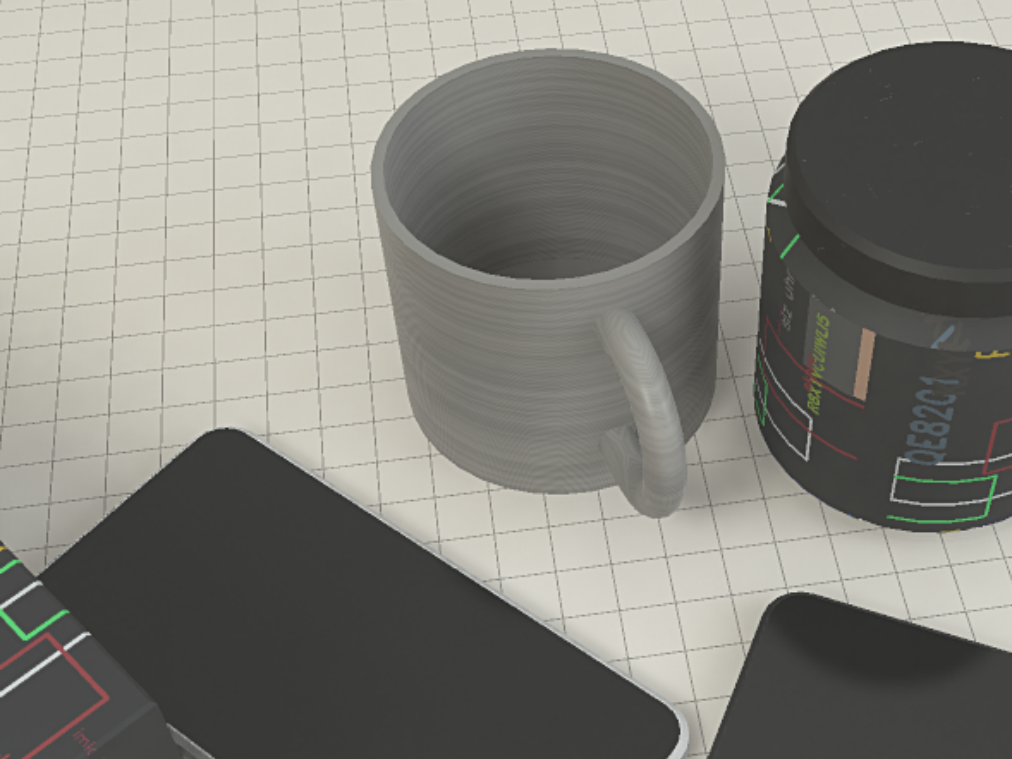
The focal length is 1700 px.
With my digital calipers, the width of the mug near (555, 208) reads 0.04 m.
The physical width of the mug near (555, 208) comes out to 0.04 m.
